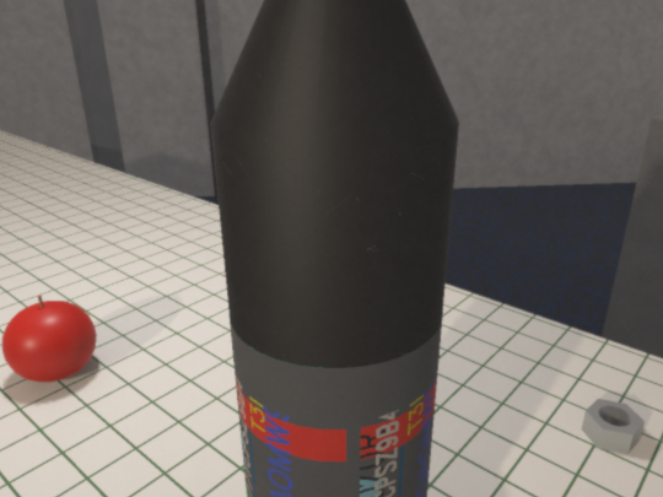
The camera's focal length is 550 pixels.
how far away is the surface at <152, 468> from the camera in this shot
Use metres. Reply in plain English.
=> Seen from the camera, the surface at <152, 468> lies at a depth of 0.355m.
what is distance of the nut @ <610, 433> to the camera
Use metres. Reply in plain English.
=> The camera sees the nut @ <610, 433> at a depth of 0.355m.
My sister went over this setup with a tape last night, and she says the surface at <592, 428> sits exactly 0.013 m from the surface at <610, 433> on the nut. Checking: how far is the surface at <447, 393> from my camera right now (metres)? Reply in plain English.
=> Along the camera's viewing axis, the surface at <447, 393> is 0.41m out.
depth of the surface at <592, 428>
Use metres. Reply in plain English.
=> The camera is separated from the surface at <592, 428> by 0.36m.
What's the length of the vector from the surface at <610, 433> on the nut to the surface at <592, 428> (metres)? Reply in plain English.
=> Straight-line distance, the surface at <610, 433> on the nut to the surface at <592, 428>: 0.013m.
